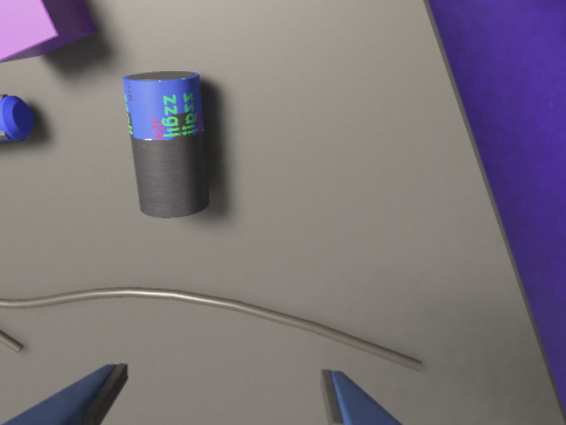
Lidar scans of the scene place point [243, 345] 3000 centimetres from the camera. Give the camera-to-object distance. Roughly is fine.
3000 centimetres can't be right. It looks like about 29 centimetres.
